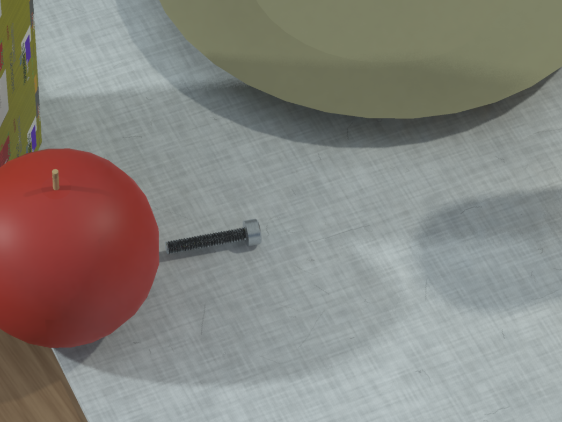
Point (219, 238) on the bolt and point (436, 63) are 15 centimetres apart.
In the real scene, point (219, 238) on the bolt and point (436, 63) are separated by 15 centimetres, point to point.
